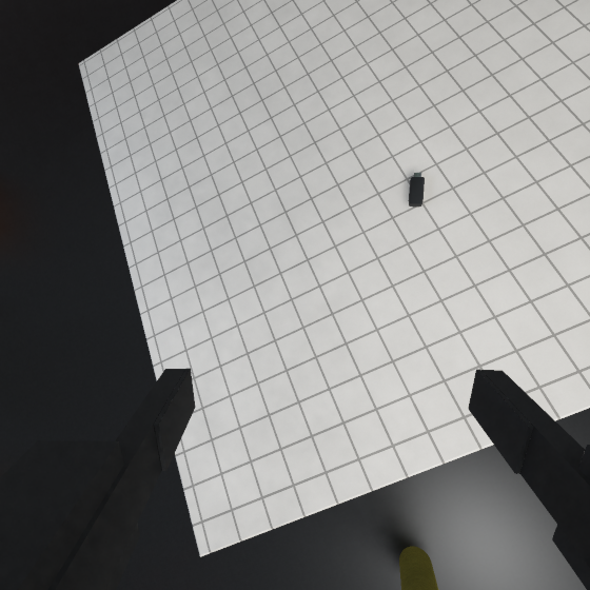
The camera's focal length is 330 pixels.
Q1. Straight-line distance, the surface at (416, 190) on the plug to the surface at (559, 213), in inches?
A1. Just about 5.4 inches.

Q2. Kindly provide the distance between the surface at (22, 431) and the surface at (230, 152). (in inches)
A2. They're about 64 inches apart.

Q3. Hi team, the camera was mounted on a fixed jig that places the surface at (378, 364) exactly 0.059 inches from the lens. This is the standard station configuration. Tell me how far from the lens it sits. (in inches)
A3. I think there's been a mix-up: it looks like 13.2 inches, not 0.059 inches.

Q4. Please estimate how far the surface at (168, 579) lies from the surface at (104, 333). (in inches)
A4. I get 36.8 inches.

